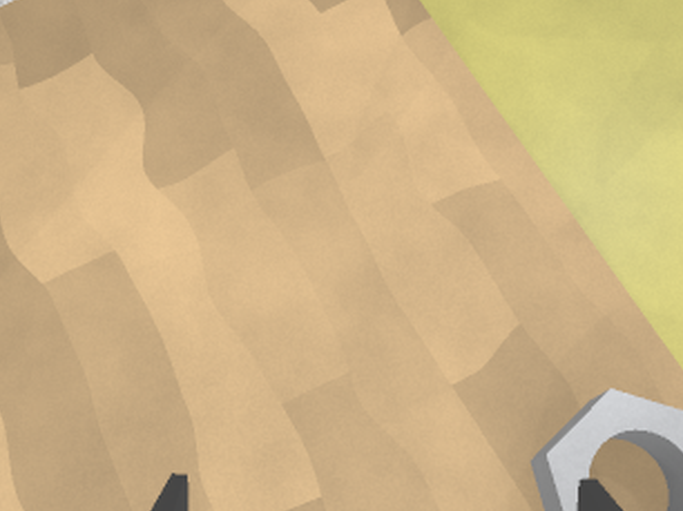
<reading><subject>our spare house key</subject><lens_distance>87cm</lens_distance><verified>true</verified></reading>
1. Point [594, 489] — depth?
Approximately 13.1cm.
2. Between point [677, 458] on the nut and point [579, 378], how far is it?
It's about 3.1cm.
